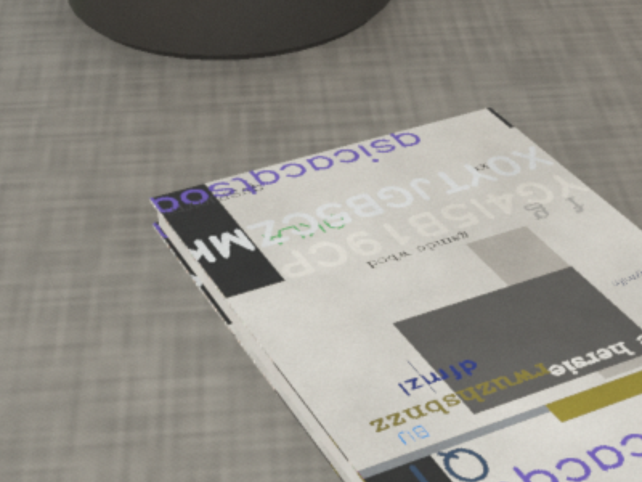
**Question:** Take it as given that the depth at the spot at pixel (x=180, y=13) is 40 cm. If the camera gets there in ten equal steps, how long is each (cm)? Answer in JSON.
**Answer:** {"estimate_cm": 4}

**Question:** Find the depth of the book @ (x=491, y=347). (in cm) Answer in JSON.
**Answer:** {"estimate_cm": 29}

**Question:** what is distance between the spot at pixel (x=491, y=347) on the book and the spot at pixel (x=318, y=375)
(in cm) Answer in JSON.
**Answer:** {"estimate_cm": 3.4}

